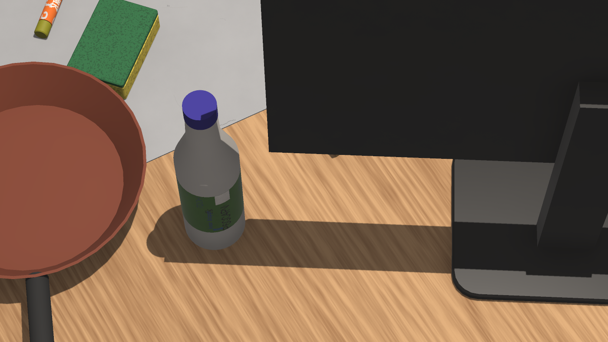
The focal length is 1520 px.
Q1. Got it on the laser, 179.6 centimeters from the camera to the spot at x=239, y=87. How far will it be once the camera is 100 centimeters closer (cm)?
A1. That comes to 79.6 centimeters.

